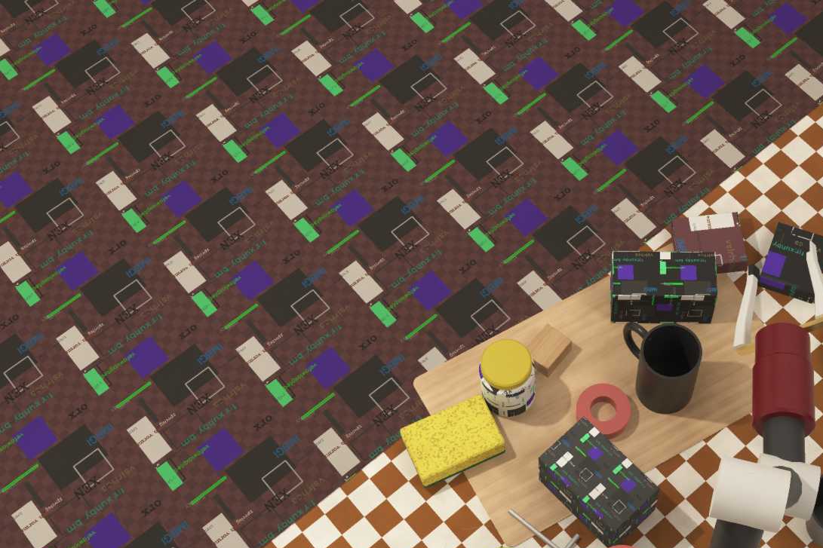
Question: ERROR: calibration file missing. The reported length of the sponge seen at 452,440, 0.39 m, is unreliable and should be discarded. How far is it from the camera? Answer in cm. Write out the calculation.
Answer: Actual size ≈ 10.5 cm
Opposite edges: (411, 459), (494, 421)
Apparent size = √((494 − 411)² + (459 − 421)²) = 91 px
Focal length ≈ 1310 px
Depth = focal length × actual size ÷ apparent size = 1310 × 10.5 ÷ 91 = 151.2 cm
